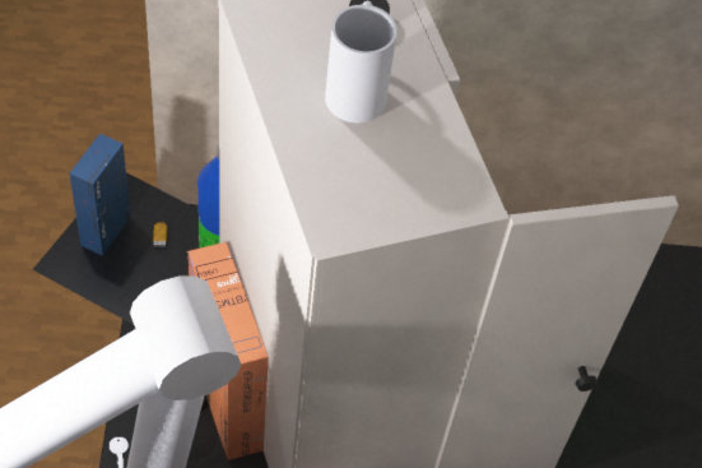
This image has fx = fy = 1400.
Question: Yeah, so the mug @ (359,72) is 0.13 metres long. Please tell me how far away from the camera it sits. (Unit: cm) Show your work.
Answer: True size = 13.0 cm (given)
Endpoints: (355, 121), (367, 1)
Apparent size = sqrt((367 - 355)^2 + (121 - 1)^2) = 121 px
Depth = focal length * true size / apparent size = 1400 * 13.0 / 121 = 150.4 cm
